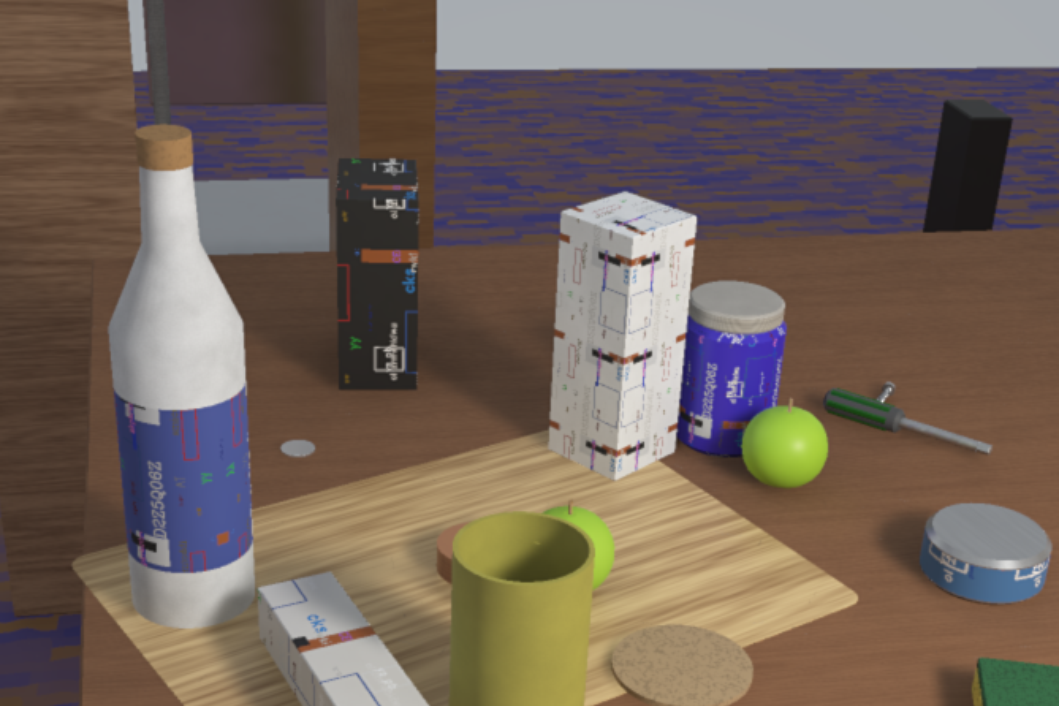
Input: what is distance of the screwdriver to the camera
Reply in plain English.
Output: In camera coordinates, the screwdriver has a depth of 1305 mm.
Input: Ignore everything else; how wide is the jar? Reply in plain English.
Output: Edge to edge, the jar spans 72 mm.
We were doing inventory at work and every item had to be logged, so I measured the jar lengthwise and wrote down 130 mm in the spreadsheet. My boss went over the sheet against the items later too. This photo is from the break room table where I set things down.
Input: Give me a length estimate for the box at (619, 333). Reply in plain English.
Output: The longest visible dimension of the box at (619, 333) is 203 mm.
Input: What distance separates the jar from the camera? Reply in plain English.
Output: Relative to the camera, the jar sits at a depth of 1190 mm.
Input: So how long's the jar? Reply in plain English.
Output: The span of the jar along its longest direction is 130 mm.
